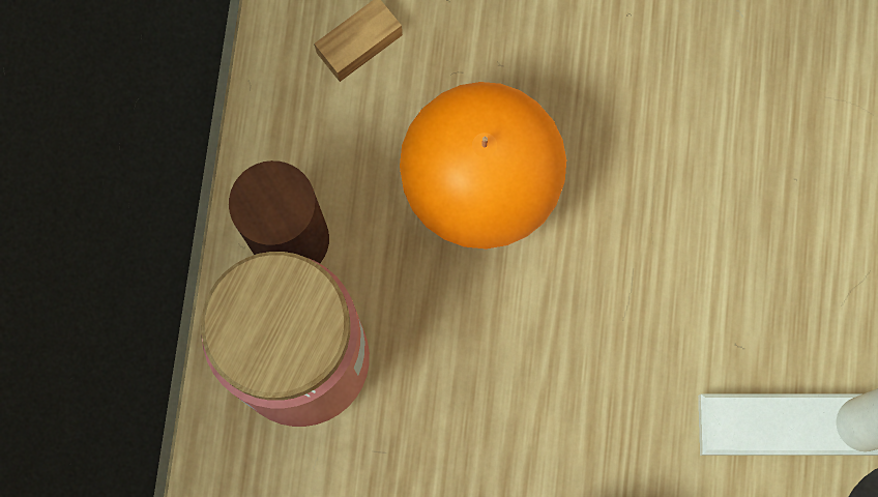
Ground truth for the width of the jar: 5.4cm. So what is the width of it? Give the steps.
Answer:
Real size ≈ 5.4 cm, as given
Answer: 5.4 cm
